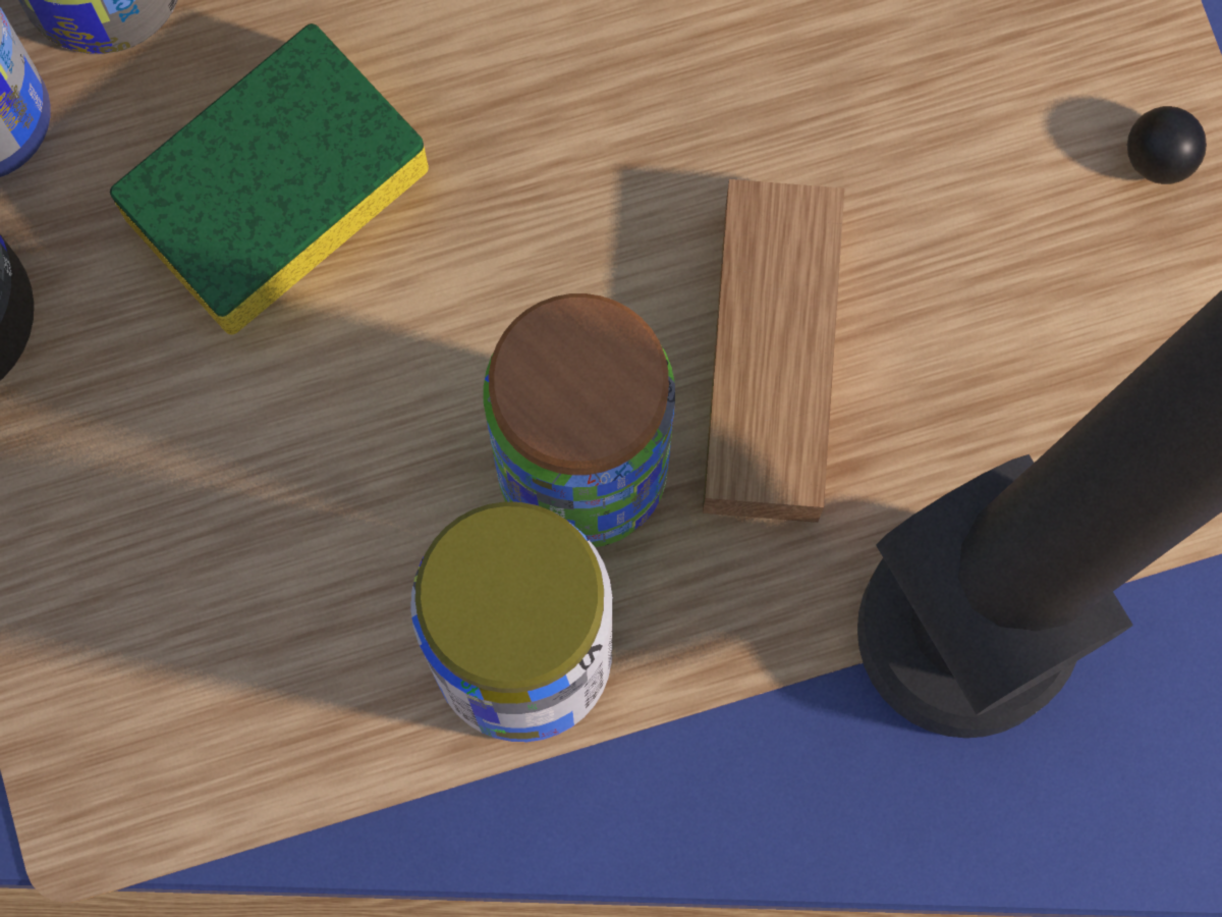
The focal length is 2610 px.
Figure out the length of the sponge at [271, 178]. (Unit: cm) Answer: 10.5 cm
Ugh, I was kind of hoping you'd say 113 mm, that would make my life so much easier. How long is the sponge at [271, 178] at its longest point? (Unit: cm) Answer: 10.5 cm
